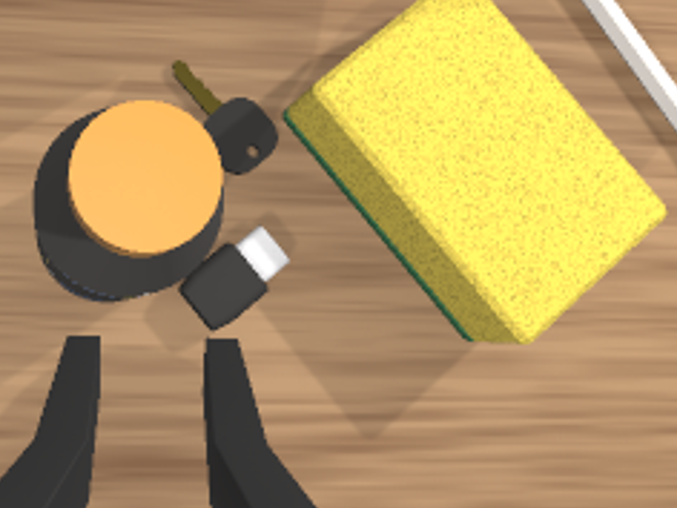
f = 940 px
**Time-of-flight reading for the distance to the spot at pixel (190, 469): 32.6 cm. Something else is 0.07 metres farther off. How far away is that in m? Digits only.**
0.396

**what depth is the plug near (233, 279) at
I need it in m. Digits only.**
0.321

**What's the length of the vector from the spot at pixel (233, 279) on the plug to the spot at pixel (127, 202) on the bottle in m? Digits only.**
0.129

